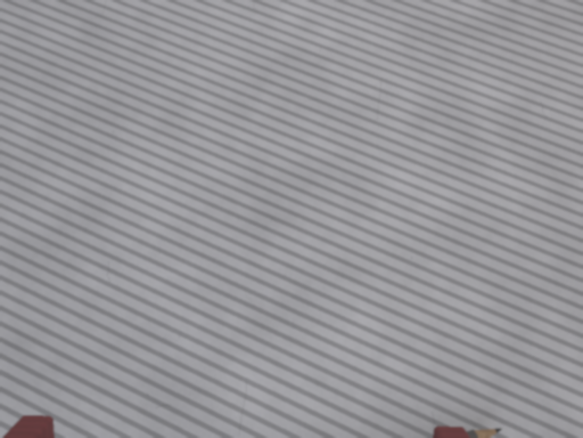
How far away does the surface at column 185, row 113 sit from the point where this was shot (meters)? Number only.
0.353
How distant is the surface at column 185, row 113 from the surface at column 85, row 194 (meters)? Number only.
0.091
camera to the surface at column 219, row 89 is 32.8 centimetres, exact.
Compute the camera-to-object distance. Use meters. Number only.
0.328
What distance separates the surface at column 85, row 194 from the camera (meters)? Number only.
0.311
